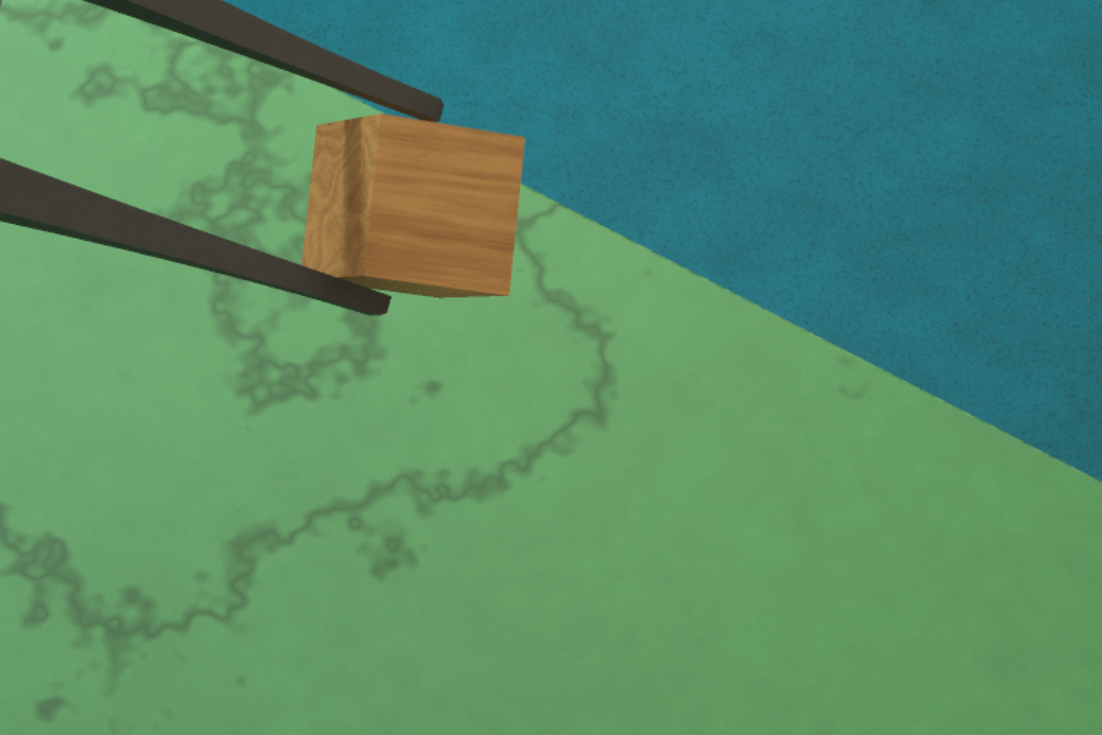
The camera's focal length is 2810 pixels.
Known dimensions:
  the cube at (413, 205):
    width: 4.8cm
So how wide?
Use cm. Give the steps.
Actual span = 4.8 cm (your figure)
So the width is 4.8 cm.
